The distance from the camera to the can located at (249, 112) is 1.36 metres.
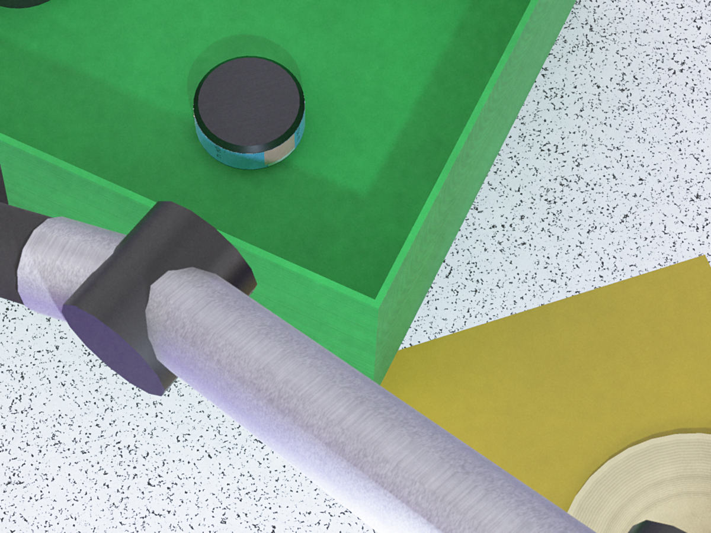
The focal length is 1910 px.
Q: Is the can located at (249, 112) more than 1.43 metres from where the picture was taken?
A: no
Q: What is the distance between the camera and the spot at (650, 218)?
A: about 1.37 metres
